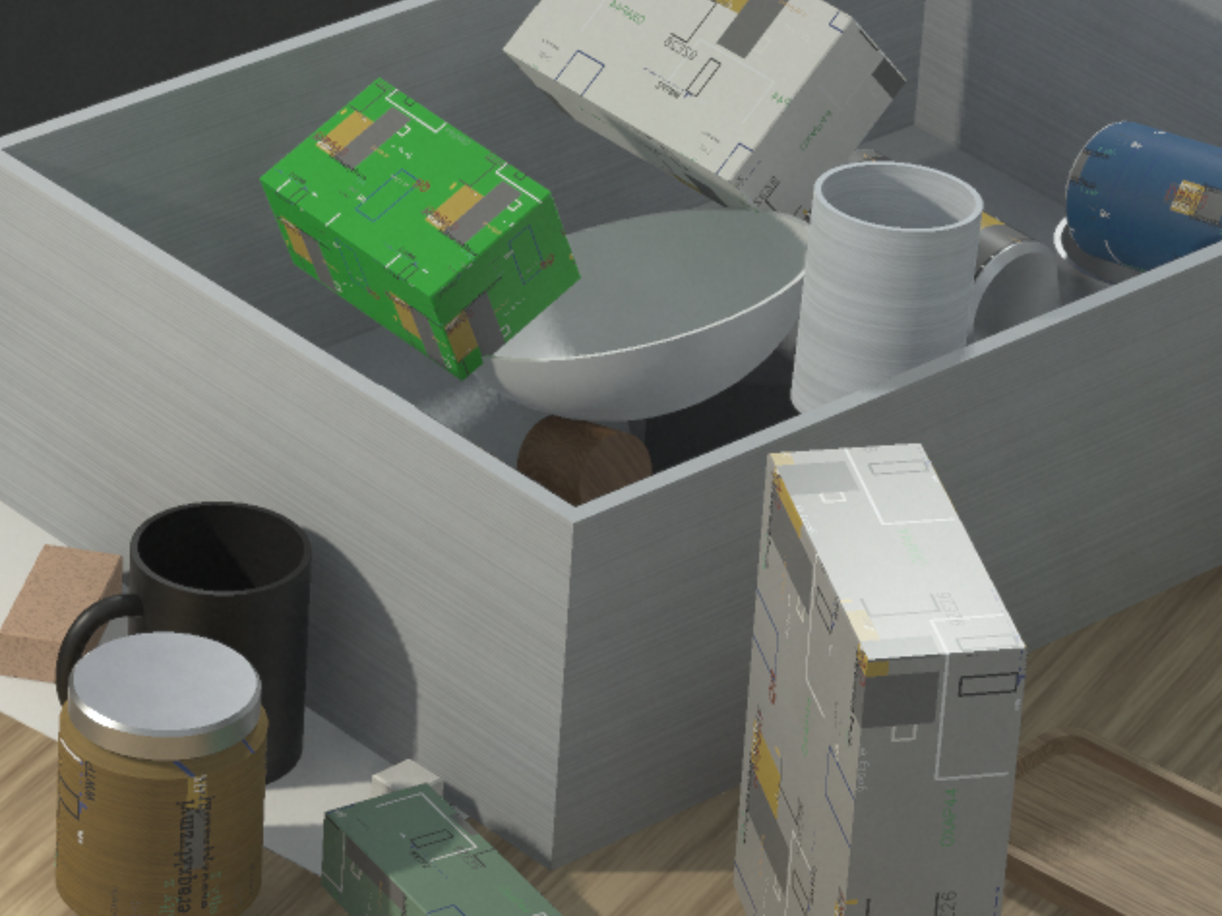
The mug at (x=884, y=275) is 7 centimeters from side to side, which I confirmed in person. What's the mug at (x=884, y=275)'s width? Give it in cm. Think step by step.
Real size = 7.0 cm (as stated)
There's nothing to calculate: the width is 7.0 cm.
